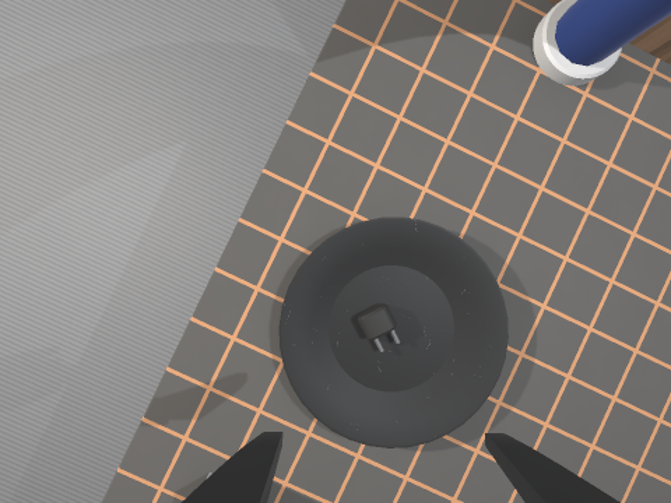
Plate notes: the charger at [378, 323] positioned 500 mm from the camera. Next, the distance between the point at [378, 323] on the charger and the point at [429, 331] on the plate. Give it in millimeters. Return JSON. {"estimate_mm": 87}
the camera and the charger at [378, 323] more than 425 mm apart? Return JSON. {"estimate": true}
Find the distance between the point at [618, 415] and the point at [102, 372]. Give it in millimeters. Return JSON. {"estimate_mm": 1932}
